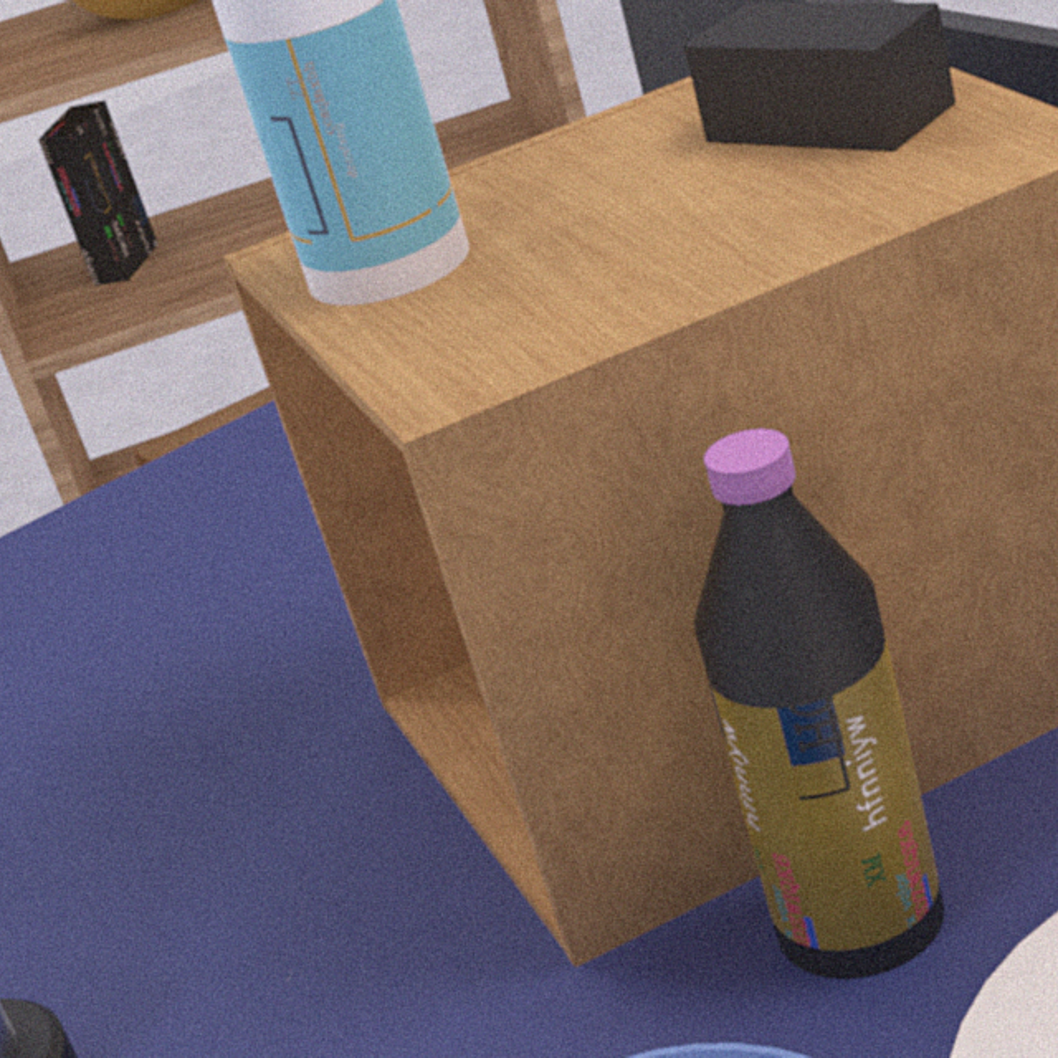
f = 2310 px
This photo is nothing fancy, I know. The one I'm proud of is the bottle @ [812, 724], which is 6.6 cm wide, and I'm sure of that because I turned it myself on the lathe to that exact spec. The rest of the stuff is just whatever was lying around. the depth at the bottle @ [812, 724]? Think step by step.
Real size = 6.6 cm (your figure)
Endpoints: (720, 725), (894, 681)
Size in the image = sqrt((894 - 720)^2 + (725 - 681)^2) = 179 px
Distance from the camera = focal length * real size / size in the image = 2310 * 6.6 / 179 = 85.2 cm
